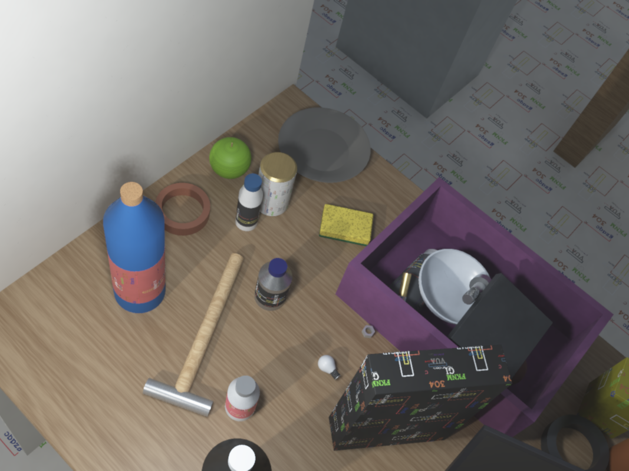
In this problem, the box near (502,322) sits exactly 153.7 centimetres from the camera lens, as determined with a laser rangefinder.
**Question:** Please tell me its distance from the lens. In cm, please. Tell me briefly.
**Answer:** The depth of the box near (502,322) is 153.7 centimetres.

